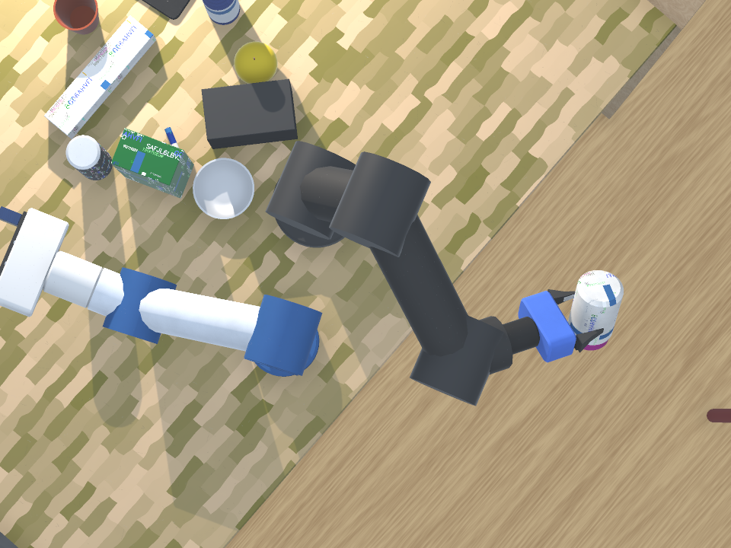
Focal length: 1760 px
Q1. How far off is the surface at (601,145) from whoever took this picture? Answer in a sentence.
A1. It's 3.7 m away.

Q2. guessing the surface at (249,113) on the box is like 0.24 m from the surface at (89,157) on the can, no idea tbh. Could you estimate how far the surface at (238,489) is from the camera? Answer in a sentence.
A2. It's about 2.78 m away.

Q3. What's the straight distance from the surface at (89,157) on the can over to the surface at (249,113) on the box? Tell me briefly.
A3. 0.25 m or so.

